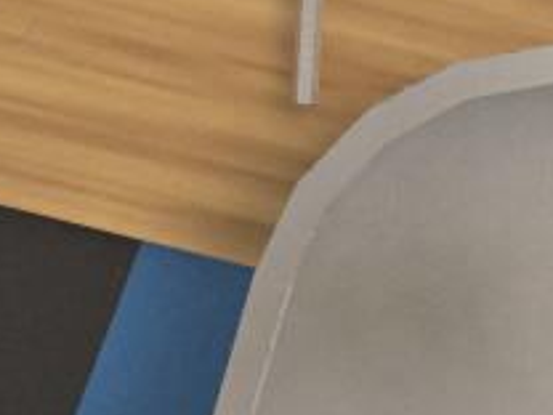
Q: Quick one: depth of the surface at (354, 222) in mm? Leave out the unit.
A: 158
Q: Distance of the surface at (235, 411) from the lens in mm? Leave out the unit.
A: 148
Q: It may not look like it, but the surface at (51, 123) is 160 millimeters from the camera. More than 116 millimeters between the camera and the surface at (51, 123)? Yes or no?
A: Yes.
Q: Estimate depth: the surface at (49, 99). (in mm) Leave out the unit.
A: 160
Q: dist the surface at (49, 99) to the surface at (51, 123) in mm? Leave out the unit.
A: 3
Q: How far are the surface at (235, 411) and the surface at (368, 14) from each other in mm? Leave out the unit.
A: 51
